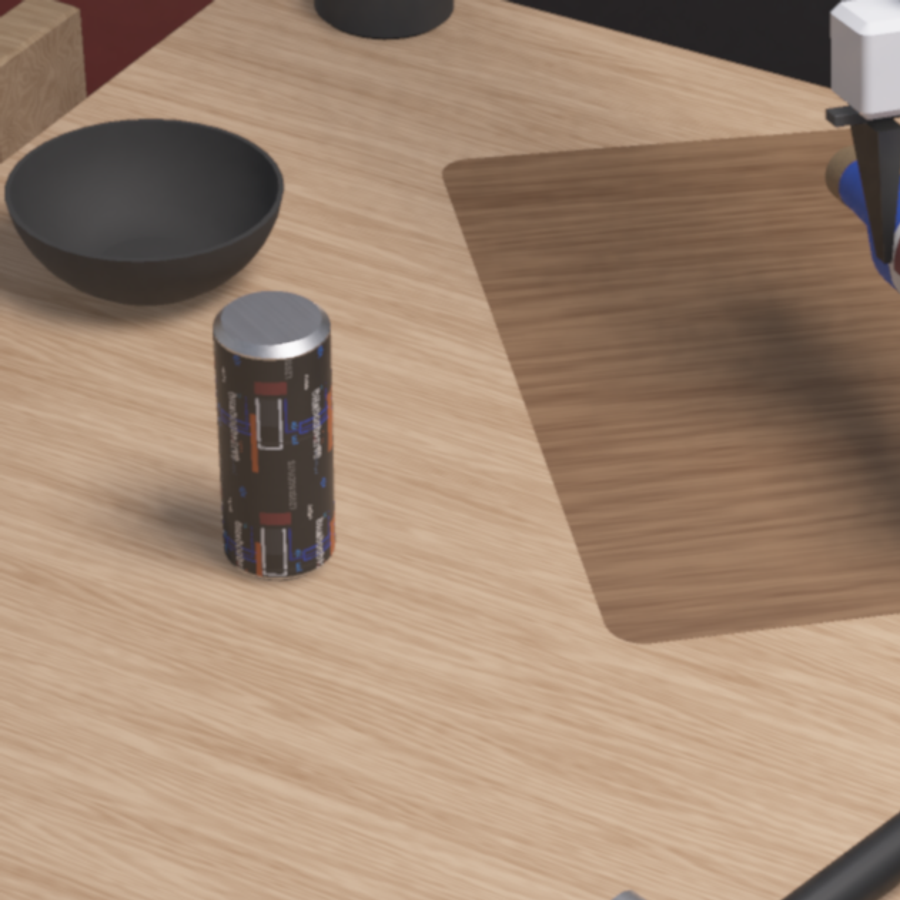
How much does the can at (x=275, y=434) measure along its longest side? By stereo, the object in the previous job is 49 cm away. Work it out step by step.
Distance from the camera ~ 137.9 cm
Edge pixels: (269, 291), (282, 580)
Size in the image = sqrt((282 - 269)**2 + (580 - 291)**2) = 289 px
Focal length ~ 2980 px
True size = distance from the camera * size in the image / focal length = 137.9 * 289 / 2980 = 13.4 cm
